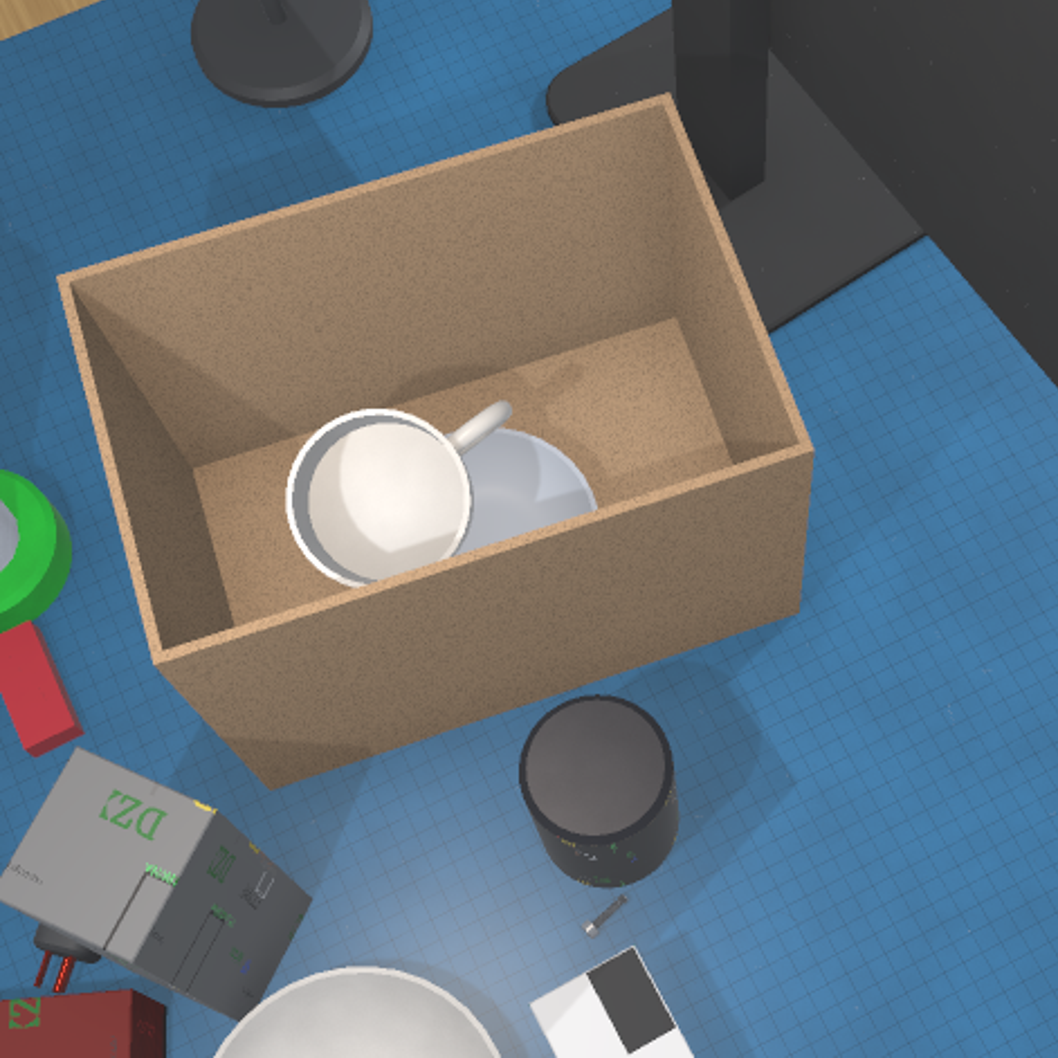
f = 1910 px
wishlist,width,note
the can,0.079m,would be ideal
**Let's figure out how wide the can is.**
0.07m

